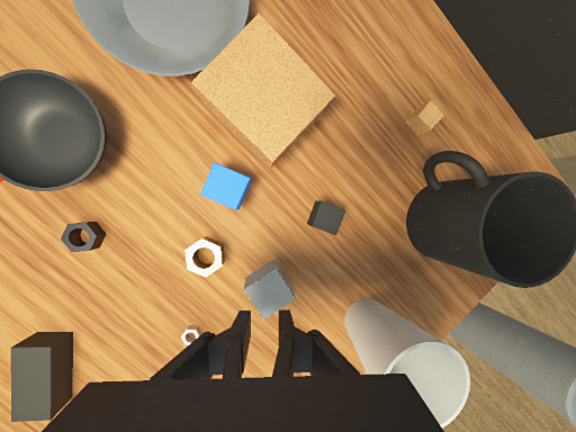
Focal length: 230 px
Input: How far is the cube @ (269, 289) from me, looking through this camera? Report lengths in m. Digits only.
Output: 0.204
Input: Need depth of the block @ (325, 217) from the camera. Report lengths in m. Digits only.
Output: 0.214
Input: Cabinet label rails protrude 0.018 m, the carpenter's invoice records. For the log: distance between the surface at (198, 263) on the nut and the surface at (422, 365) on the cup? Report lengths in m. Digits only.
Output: 0.224
